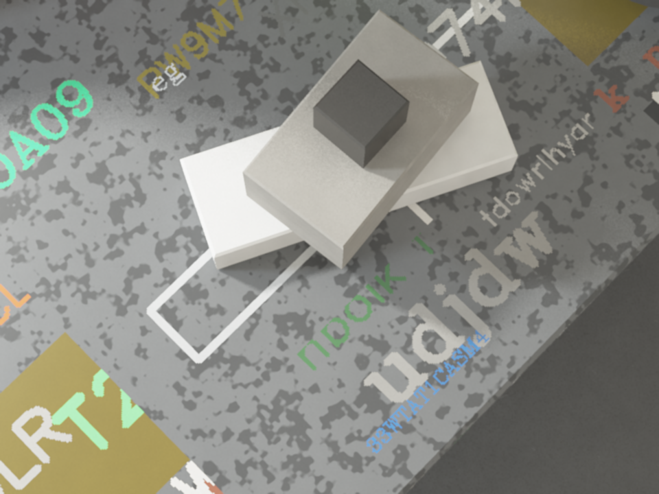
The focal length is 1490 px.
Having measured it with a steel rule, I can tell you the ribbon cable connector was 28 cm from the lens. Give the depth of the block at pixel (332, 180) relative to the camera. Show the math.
True span ~ 8.4 cm
Edge pixels: (287, 226), (431, 48)
Span in pixels = sqrt((431 - 287)**2 + (226 - 48)**2) = 229 px
Depth = focal length * true span / span in pixels = 1490 * 8.4 / 229 = 54.7 cm
